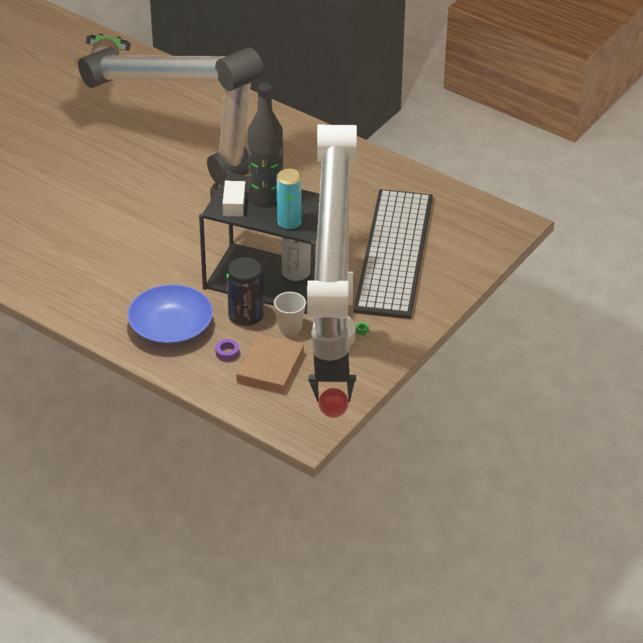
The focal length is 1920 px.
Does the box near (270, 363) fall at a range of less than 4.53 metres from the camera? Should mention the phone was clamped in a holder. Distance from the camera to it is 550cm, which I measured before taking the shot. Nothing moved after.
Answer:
no
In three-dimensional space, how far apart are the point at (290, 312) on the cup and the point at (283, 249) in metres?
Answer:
around 0.2 metres
